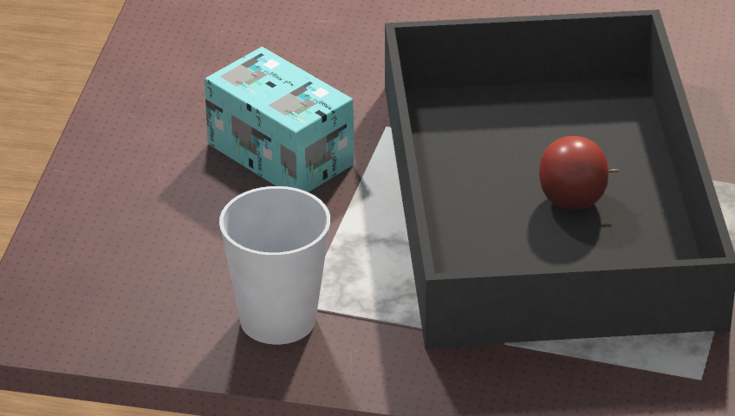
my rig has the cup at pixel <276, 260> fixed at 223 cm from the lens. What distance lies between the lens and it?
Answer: 223 cm.
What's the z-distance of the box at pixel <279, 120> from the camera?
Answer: About 244 cm.
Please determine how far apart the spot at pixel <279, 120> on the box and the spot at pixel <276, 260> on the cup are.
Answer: About 24 cm.
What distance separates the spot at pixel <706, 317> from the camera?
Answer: About 231 cm.
